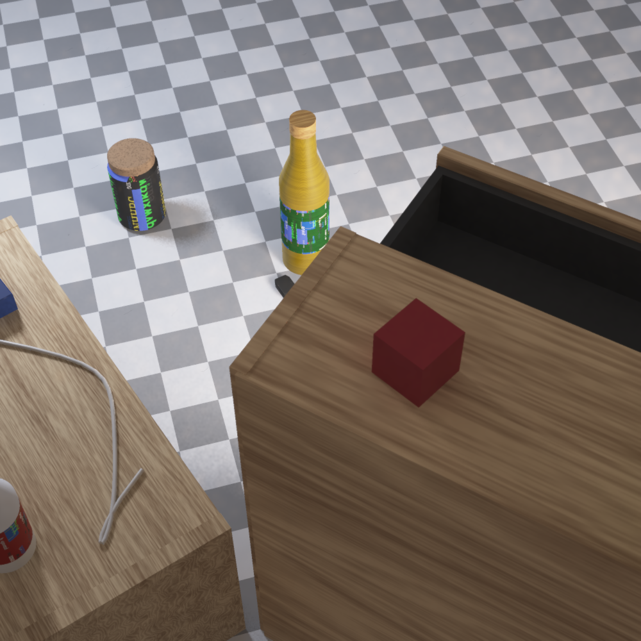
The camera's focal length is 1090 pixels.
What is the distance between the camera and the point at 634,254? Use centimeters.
84.5 centimeters
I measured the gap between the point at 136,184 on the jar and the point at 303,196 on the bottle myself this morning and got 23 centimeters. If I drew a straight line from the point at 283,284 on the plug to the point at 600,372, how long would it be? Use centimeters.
67.1 centimeters
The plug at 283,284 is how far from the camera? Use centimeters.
136.2 centimeters
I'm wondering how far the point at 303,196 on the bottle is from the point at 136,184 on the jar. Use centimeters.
23 centimeters
